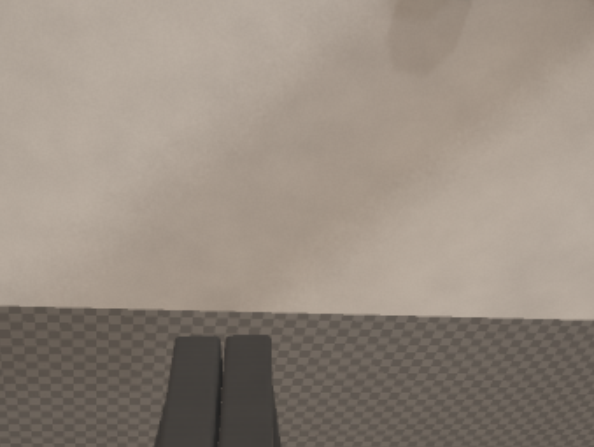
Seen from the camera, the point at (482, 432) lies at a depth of 168.2 centimetres.
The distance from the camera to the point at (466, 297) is 30.6 centimetres.
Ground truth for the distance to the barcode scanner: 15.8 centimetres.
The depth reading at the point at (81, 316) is 130.2 centimetres.
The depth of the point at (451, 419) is 163.7 centimetres.
